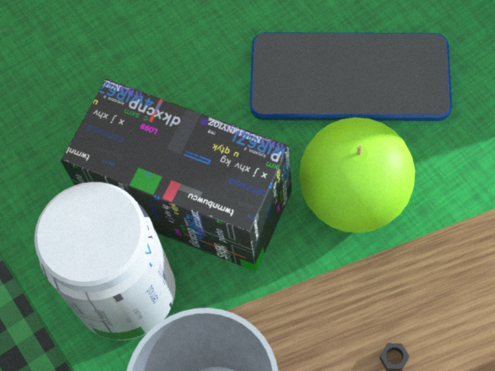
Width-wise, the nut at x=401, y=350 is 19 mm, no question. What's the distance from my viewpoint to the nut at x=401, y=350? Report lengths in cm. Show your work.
Physical size ~ 1.9 cm (your figure)
Edge pixels: (382, 350), (405, 363)
Size in the image = sqrt((405 - 382)**2 + (363 - 350)**2) = 26 px
Focal length ~ 1010 px
Depth = focal length * physical size / size in the image = 1010 * 1.9 / 26 = 73.8 cm
